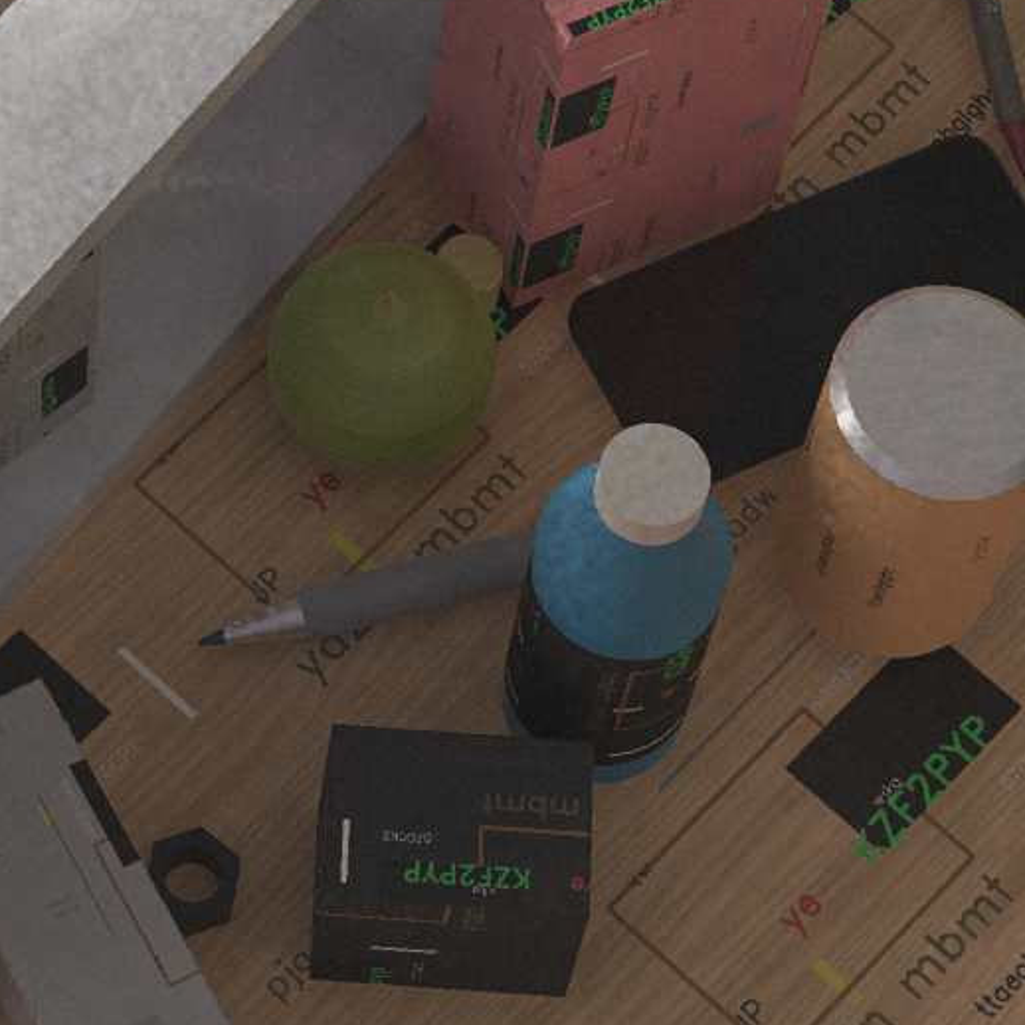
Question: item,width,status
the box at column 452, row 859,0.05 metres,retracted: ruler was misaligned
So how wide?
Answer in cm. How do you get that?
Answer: Depth ≈ 144.5 cm
Endpoints: (317, 851), (591, 870)
Size in pixels = √((591 - 317)² + (870 - 851)²) = 275 px
Focal length ≈ 5260 px
Physical size = depth × size in pixels / focal length = 144.5 × 275 / 5260 = 7.6 cm
